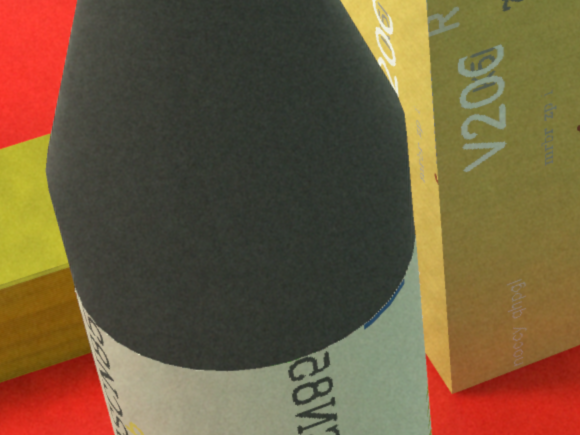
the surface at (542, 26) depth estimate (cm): 36.8
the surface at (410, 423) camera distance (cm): 32.7
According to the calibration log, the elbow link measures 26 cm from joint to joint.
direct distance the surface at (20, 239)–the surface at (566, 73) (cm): 14.3
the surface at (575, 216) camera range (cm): 41
